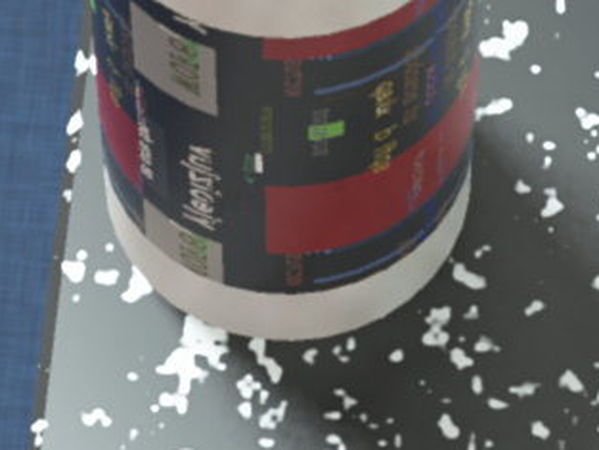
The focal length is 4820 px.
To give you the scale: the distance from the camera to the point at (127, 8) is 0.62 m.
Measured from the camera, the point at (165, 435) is 0.68 m away.
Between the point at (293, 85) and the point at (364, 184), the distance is 0.033 m.
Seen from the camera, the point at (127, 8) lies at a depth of 0.62 m.
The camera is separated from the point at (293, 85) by 0.619 m.
